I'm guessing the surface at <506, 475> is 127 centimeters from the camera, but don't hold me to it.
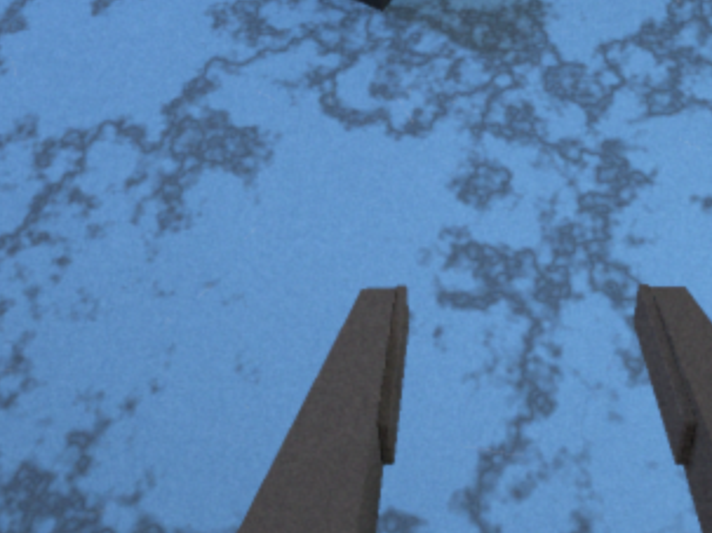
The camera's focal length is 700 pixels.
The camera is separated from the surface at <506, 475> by 32.3 centimeters.
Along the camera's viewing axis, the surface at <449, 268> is 36.4 centimeters out.
